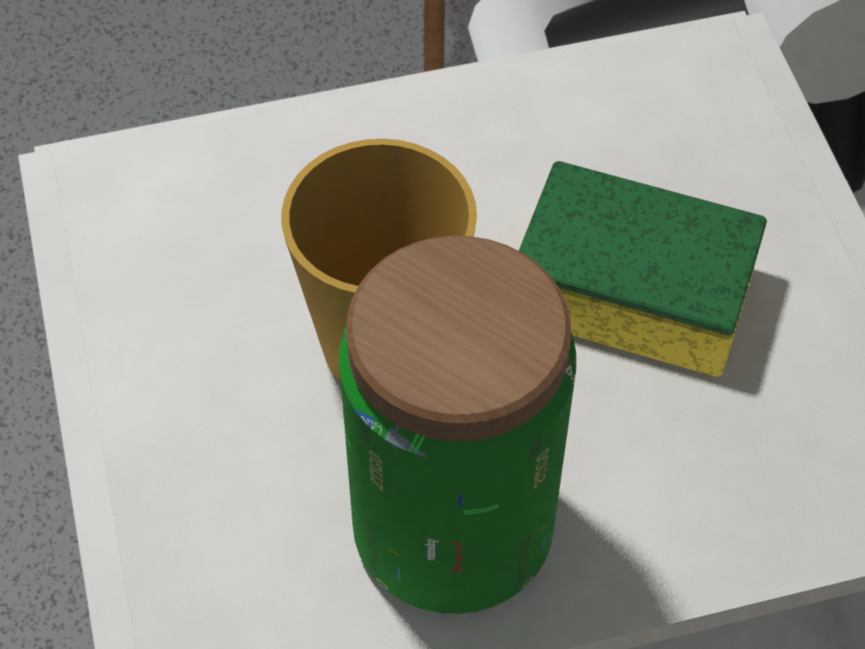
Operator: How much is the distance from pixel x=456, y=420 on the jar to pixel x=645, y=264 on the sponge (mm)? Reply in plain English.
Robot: Pixel x=456, y=420 on the jar and pixel x=645, y=264 on the sponge are 185 mm apart.
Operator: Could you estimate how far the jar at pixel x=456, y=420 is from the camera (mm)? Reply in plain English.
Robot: Along the camera's viewing axis, the jar at pixel x=456, y=420 is 505 mm out.
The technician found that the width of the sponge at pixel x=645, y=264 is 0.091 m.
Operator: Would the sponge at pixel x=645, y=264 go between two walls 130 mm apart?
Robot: yes
